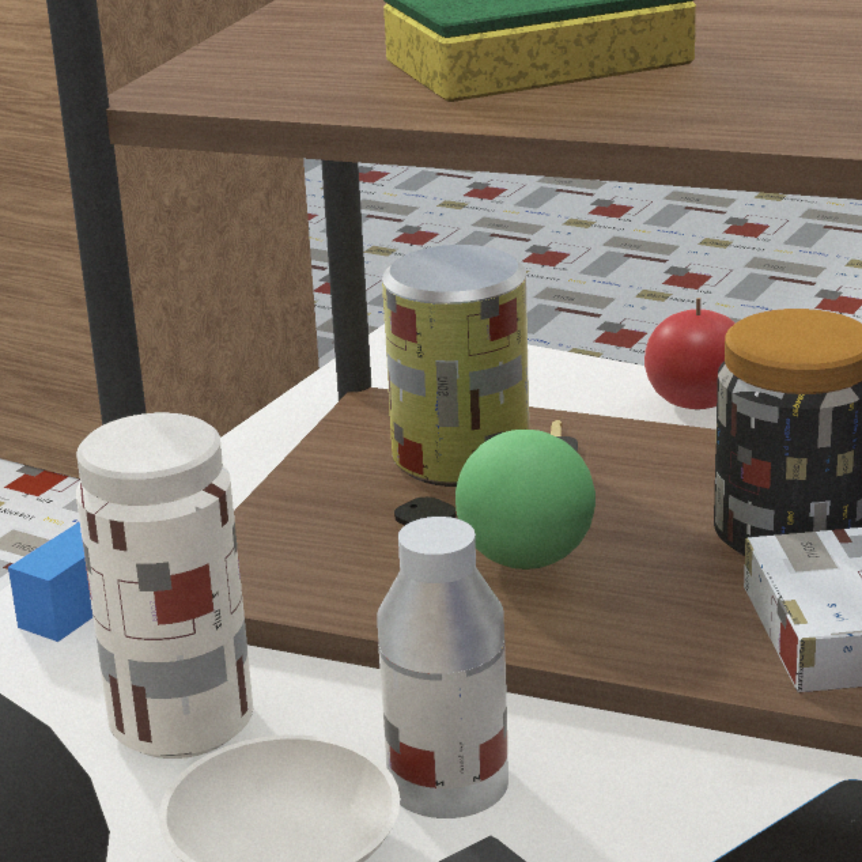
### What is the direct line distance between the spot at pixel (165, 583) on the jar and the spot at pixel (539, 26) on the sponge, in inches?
10.8 inches.

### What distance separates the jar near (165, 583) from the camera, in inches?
30.6 inches.

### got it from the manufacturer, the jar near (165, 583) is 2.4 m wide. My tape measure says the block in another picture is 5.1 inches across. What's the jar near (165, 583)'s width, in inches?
It looks closer to 2.4 inches, so I'd double-check that 2.4 m.

